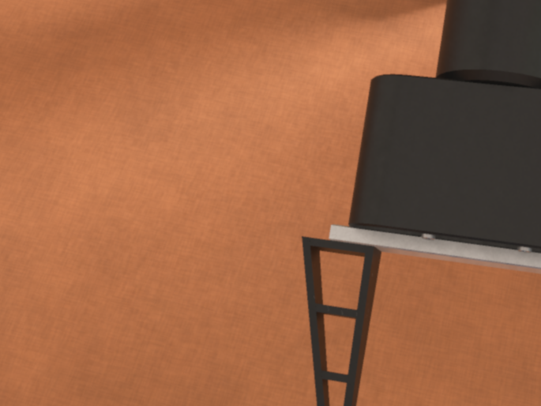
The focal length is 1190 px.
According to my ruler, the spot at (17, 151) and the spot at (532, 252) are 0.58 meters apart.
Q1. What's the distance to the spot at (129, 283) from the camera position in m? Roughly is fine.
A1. 0.93

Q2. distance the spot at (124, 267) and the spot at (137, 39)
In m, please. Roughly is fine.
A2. 0.23

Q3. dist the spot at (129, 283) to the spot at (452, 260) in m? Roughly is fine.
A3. 0.43

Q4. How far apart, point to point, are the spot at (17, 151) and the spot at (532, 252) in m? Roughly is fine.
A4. 0.58

